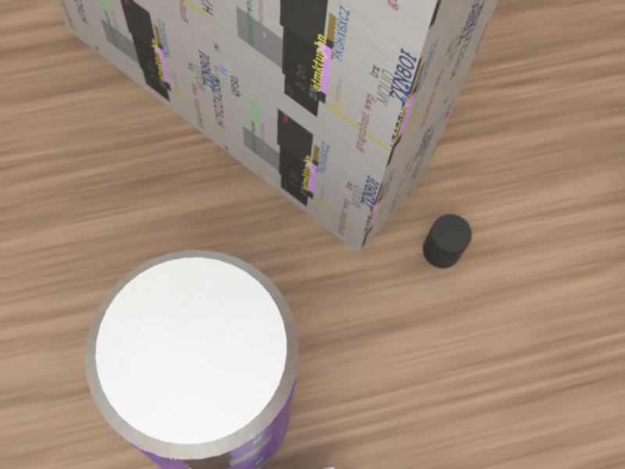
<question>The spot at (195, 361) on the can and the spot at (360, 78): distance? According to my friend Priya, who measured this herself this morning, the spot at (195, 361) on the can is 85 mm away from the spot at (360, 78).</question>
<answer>85 mm</answer>
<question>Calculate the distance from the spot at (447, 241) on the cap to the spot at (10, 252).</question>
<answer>~165 mm</answer>
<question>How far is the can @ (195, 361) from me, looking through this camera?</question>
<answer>~205 mm</answer>
